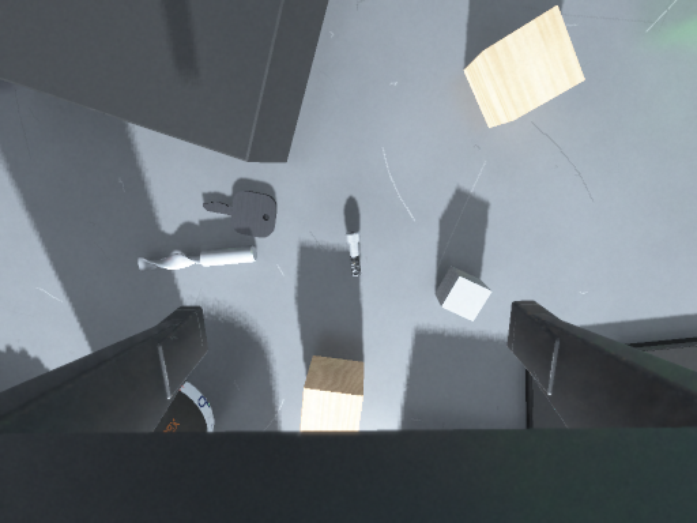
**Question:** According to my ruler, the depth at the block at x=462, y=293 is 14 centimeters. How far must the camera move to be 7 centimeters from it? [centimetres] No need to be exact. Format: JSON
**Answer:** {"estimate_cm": 7}

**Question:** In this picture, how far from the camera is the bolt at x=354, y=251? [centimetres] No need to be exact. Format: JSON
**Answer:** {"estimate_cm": 15}

